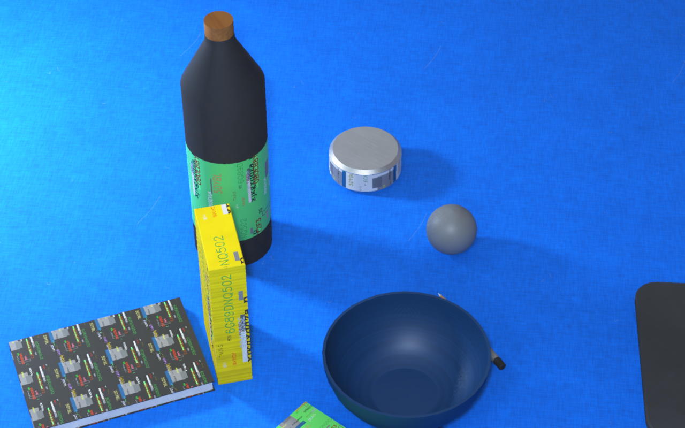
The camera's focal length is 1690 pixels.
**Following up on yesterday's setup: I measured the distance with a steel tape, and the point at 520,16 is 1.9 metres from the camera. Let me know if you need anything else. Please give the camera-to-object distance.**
1.9 metres.

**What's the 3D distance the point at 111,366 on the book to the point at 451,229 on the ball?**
0.34 metres.

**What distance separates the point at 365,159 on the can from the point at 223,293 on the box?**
0.31 metres.

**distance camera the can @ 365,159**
1.68 metres.

